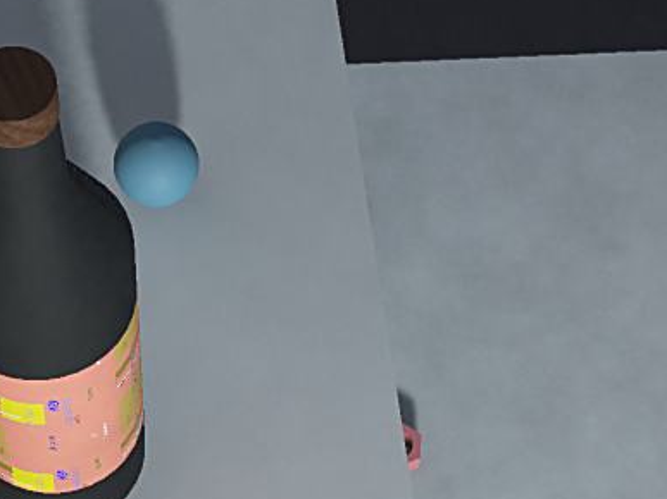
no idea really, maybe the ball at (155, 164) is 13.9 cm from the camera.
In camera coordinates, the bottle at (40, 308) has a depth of 86.9 cm.
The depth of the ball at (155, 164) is 108.8 cm.
